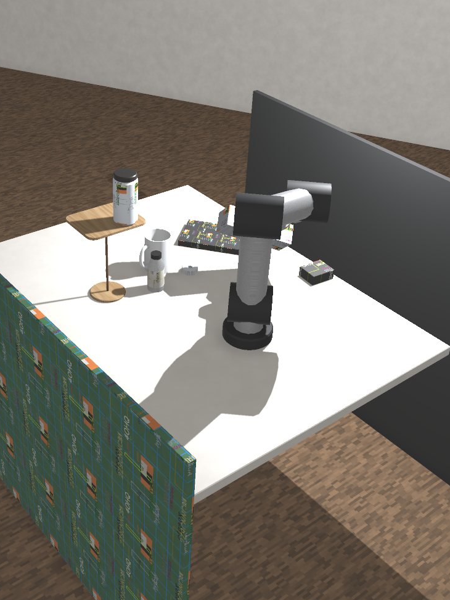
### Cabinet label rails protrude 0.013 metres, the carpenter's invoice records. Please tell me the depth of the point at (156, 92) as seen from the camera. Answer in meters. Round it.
5.7 metres

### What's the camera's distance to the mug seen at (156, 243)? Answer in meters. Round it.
2.3 metres

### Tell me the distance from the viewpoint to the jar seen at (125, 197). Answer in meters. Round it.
2.1 metres

